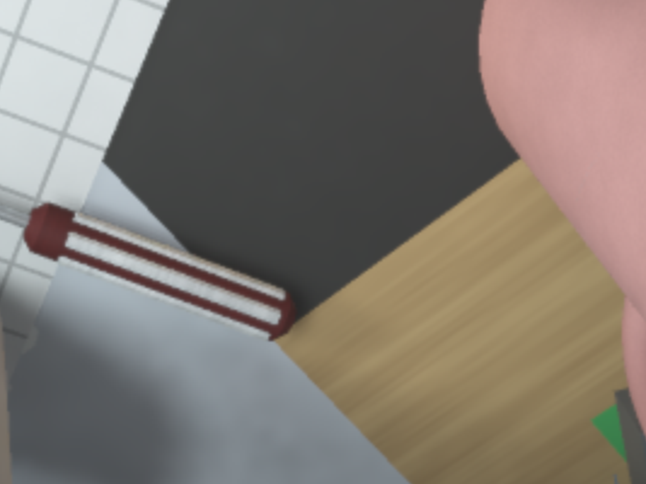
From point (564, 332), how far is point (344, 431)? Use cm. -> 6.4
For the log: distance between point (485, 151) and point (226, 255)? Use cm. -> 6.9
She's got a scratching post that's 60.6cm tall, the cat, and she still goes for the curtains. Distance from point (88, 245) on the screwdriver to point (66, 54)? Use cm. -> 4.6
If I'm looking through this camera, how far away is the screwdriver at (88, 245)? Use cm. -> 29
